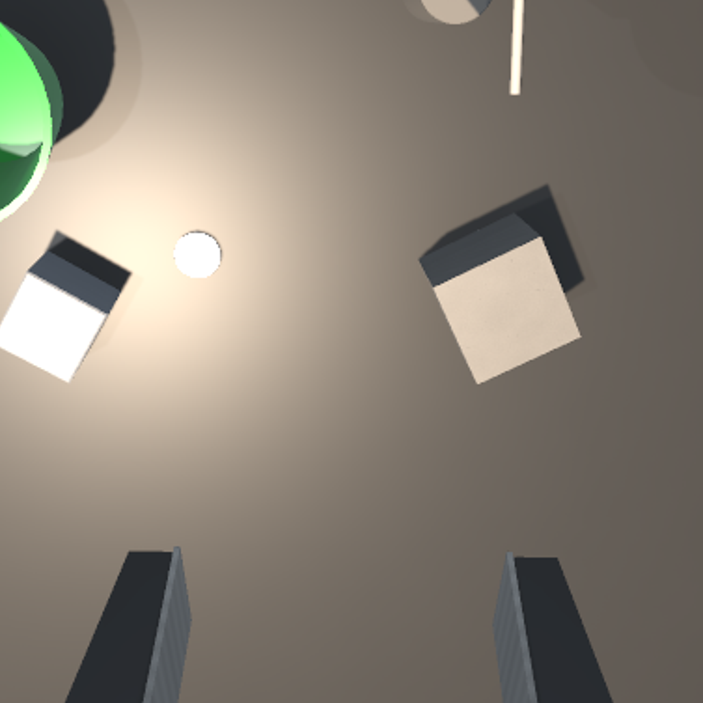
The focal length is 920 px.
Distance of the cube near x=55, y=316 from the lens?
40.7 cm
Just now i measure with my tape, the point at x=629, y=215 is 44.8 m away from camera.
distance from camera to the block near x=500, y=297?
40.4 cm
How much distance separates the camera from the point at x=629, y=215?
I think there's been a mix-up: it looks like 44.8 cm, not 44.8 m.
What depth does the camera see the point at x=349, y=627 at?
52 cm
